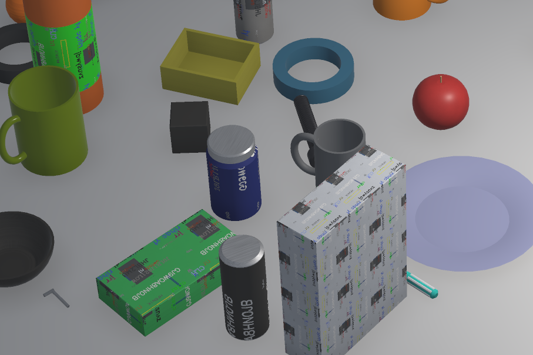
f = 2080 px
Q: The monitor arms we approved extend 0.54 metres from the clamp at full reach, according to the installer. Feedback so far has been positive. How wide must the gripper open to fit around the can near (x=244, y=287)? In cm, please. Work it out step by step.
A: Distance from the camera ≈ 243.7 cm
Endpoints: (222, 289), (266, 285)
Apparent span = sqrt((266 - 222)^2 + (289 - 285)^2) = 44 px
Actual span = distance from the camera * apparent span / focal length = 243.7 * 44 / 2080 = 5.2 cm
